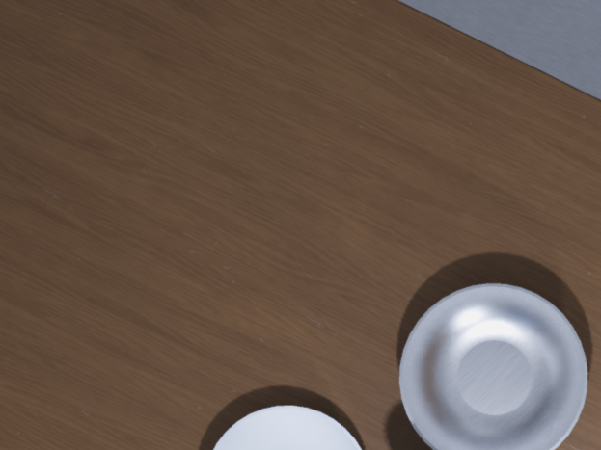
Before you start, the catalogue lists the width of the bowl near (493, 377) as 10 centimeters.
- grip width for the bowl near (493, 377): 10 centimeters
